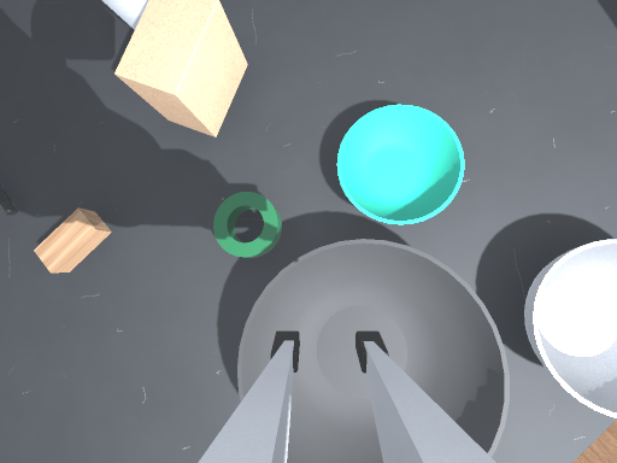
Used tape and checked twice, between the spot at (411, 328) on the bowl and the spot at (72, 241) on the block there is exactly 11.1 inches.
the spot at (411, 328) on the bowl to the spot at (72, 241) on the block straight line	11.1 inches.
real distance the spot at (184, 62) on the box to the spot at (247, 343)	7.5 inches.
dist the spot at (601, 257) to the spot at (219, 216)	10.8 inches.
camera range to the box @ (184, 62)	7.6 inches.
